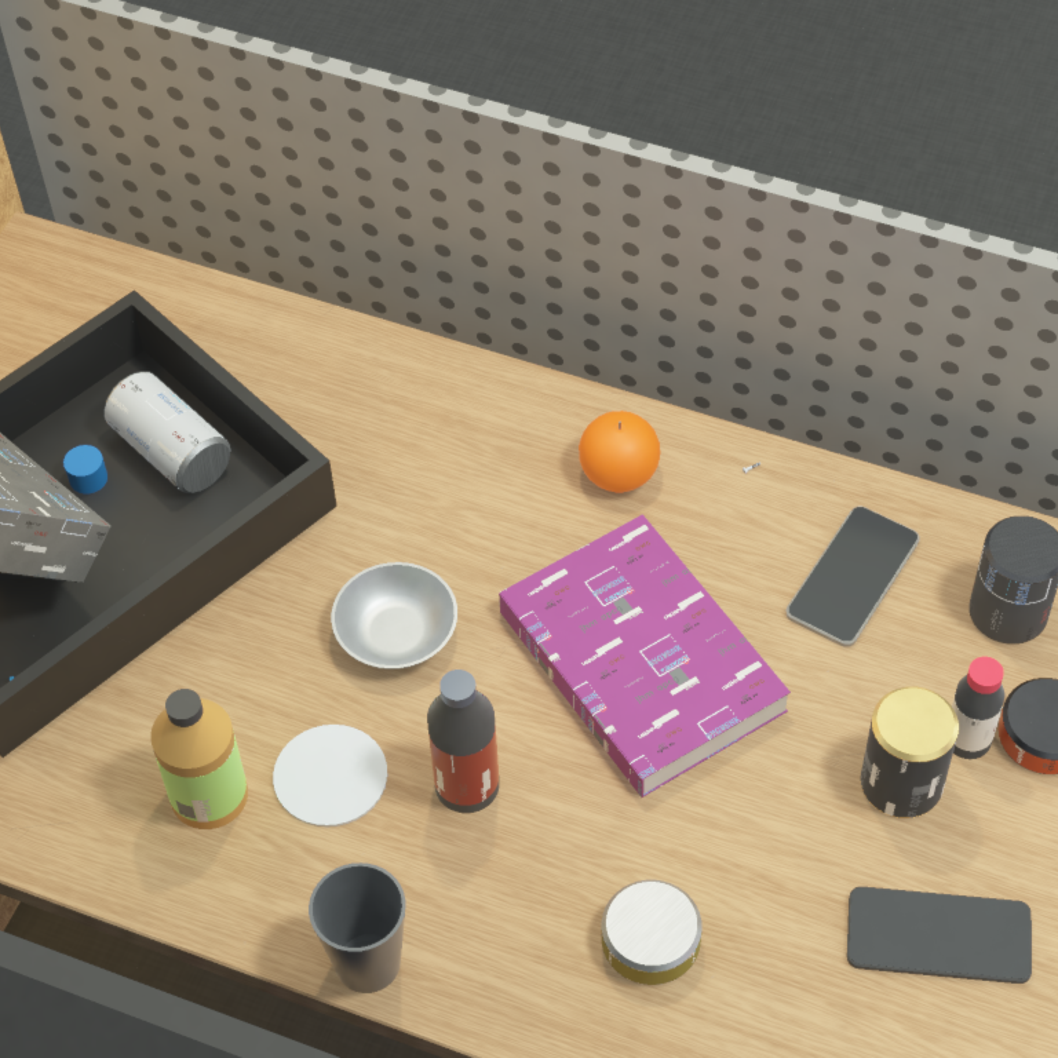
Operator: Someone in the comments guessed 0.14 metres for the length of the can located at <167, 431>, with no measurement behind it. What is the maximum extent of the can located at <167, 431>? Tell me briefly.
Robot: About 0.13 metres.
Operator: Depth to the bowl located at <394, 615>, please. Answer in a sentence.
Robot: I'd say 2.14 metres.
